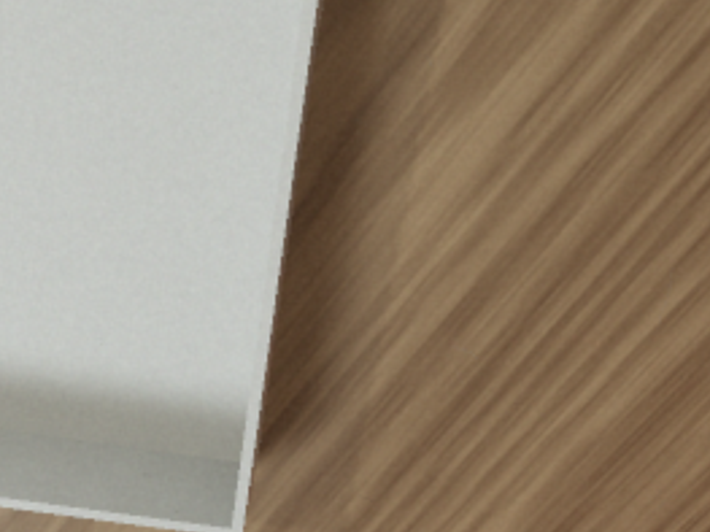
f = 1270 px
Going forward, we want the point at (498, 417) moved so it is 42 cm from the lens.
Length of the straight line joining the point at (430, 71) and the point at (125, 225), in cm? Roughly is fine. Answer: 12 cm or so.
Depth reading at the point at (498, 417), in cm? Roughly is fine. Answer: Looks like 48 cm.
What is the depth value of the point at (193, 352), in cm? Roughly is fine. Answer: 47 cm from the camera.
